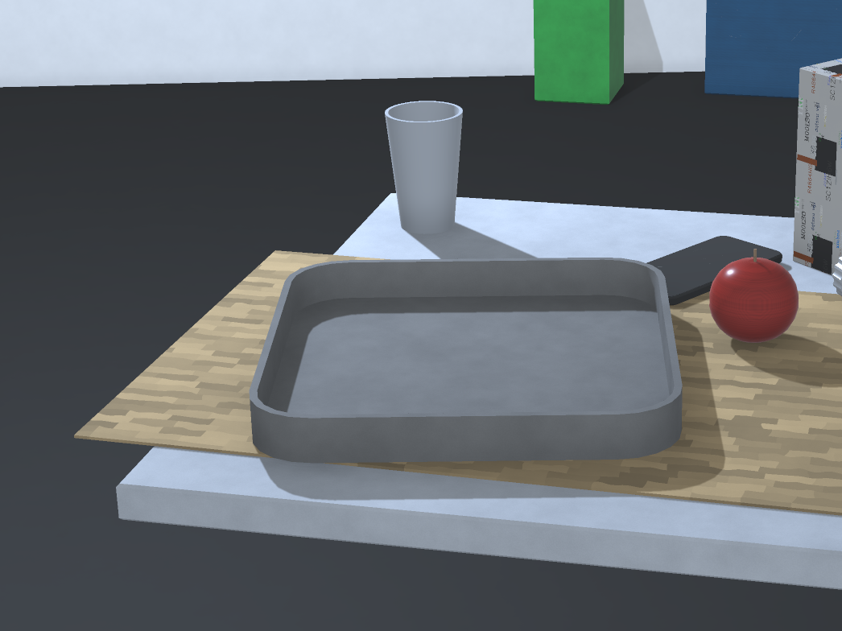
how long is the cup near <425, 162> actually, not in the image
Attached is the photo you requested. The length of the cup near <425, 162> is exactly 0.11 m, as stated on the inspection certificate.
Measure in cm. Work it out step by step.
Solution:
Real size = 11.0 cm (your figure)
Answer: 11.0 cm
